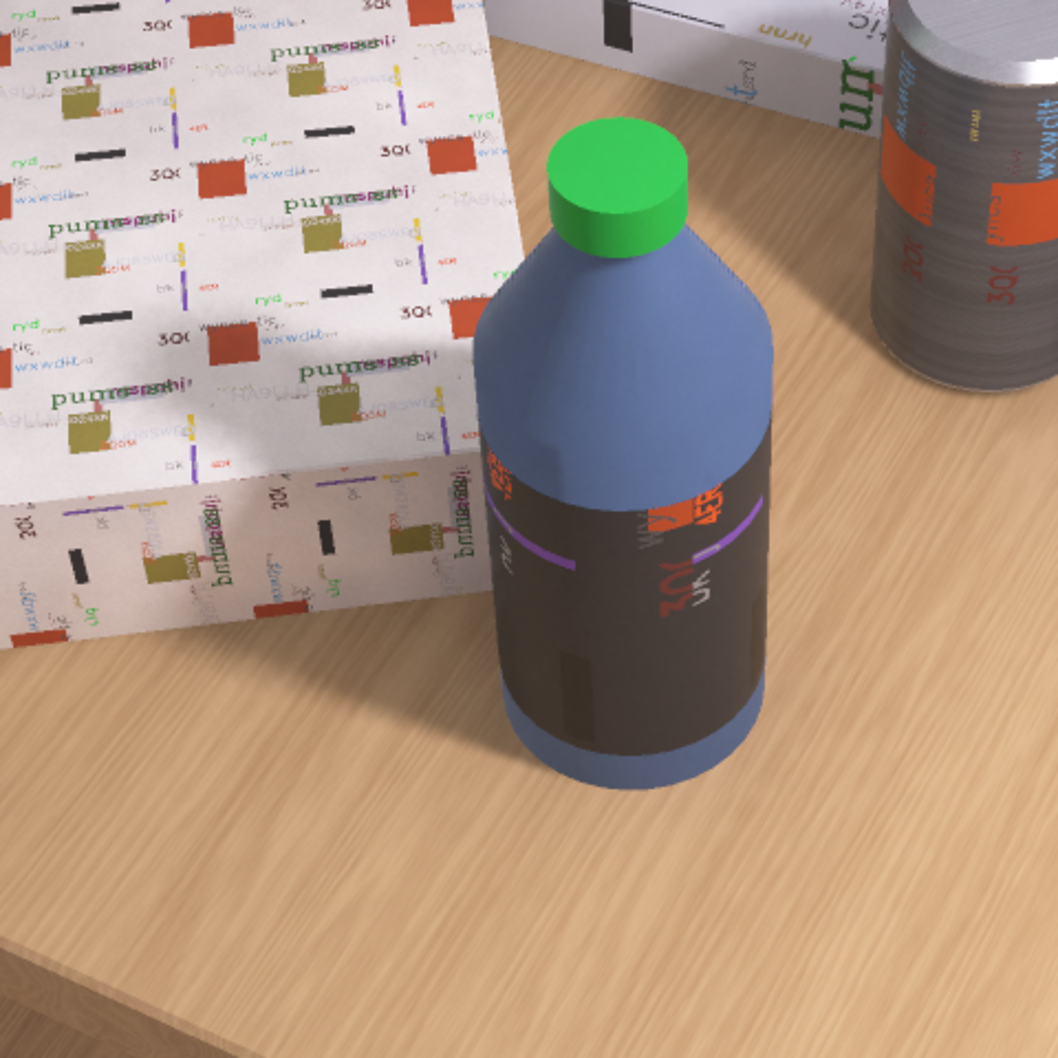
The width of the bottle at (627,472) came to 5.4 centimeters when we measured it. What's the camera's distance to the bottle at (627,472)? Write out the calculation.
Real size ~ 5.4 cm (given)
Endpoints: (481, 454), (770, 454)
Size in the image = 770 - 481 = 289 px
Focal length ~ 2920 px
Depth = focal length * real size / size in the image = 2920 * 5.4 / 289 = 54.6 cm
